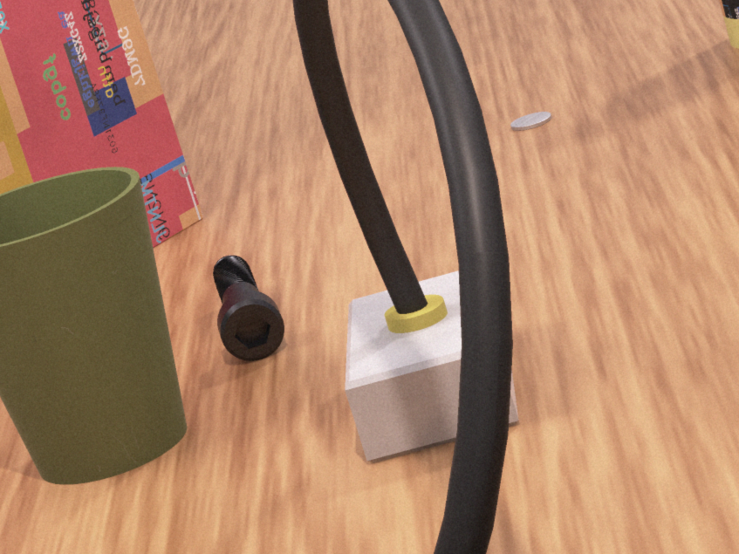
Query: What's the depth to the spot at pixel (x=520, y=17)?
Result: The camera is 141.5 cm from the spot at pixel (x=520, y=17).
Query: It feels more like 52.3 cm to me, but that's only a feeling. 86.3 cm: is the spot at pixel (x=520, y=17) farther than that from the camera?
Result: yes
